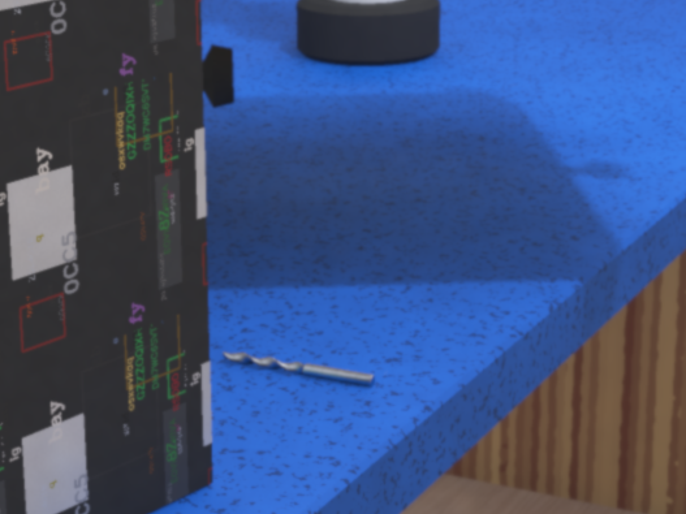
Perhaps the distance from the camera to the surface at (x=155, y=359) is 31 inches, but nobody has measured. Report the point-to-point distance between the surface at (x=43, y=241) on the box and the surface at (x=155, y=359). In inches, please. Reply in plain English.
2.4 inches
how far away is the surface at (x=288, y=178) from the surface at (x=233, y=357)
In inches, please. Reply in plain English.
Roughly 9.6 inches in a straight line.
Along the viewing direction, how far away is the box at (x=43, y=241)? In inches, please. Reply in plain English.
Maybe 20.2 inches.
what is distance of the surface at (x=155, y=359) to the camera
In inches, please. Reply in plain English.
Its depth is about 21.9 inches.
